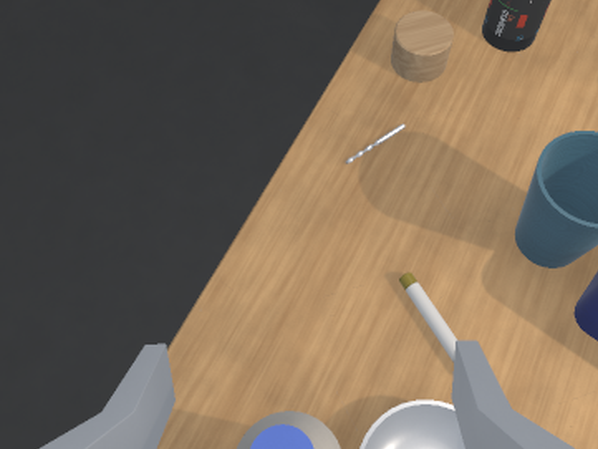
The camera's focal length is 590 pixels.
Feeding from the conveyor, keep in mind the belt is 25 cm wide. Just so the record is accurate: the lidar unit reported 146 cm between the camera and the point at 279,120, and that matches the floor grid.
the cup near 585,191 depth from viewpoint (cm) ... 50
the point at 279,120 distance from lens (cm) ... 146
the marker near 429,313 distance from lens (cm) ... 48
